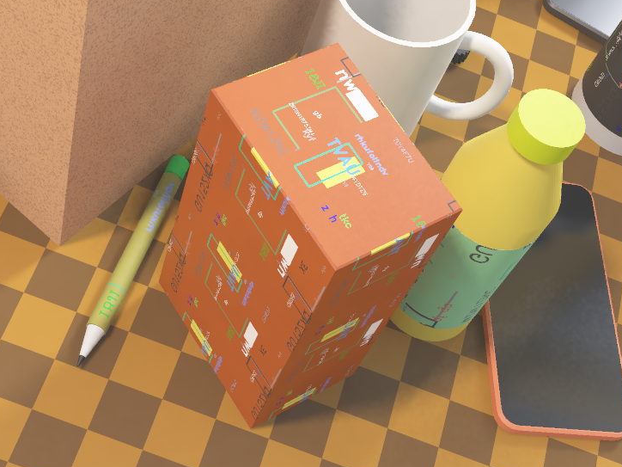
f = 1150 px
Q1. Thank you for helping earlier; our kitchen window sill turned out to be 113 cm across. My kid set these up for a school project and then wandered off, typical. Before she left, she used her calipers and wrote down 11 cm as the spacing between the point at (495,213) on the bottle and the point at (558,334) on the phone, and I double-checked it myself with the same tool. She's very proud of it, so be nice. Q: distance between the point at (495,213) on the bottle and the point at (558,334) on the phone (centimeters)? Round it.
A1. 11

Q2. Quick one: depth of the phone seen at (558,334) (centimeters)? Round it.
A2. 50

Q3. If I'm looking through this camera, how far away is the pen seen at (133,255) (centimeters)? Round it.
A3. 46

